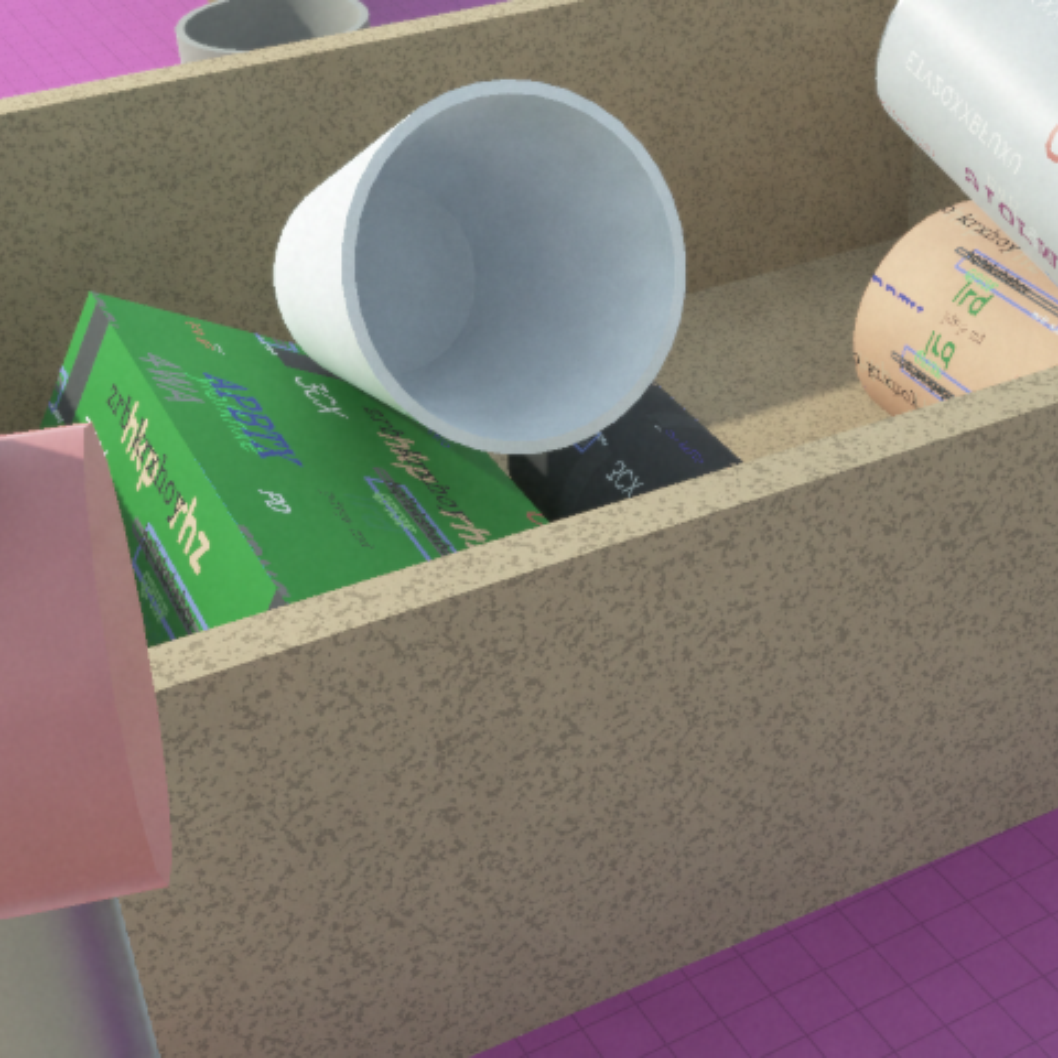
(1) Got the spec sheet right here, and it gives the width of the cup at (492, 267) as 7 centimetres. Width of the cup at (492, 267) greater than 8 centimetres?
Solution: No.
